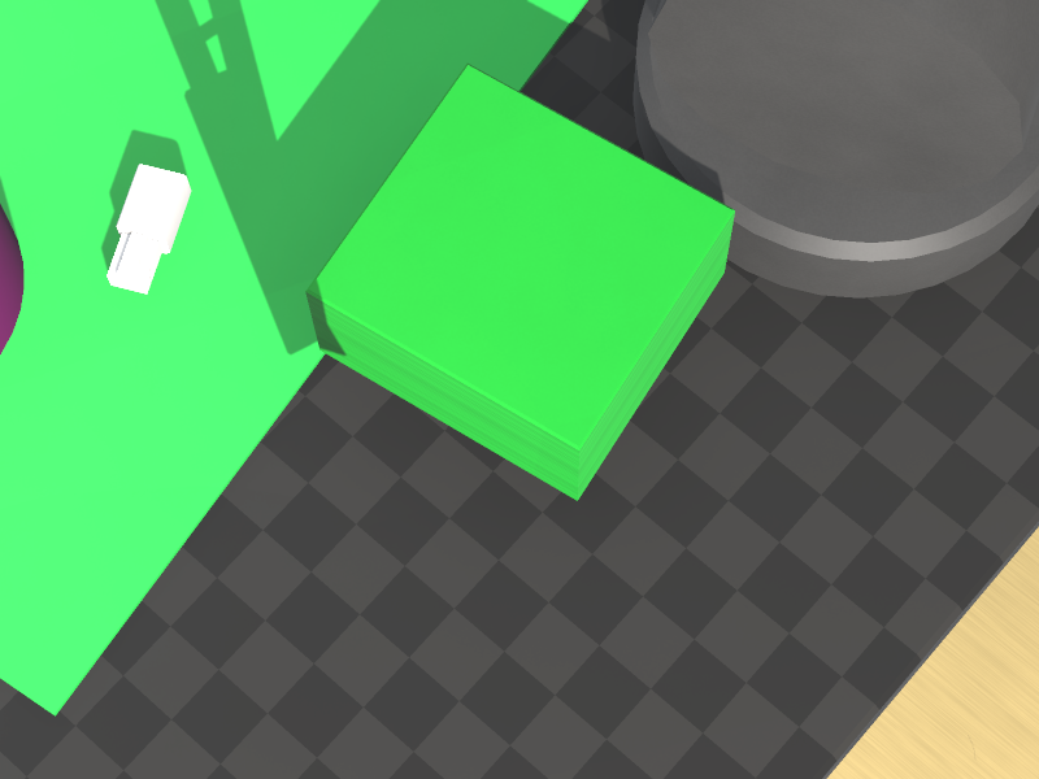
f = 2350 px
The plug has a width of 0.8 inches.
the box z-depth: 30.5 inches.
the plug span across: 0.8 inches.
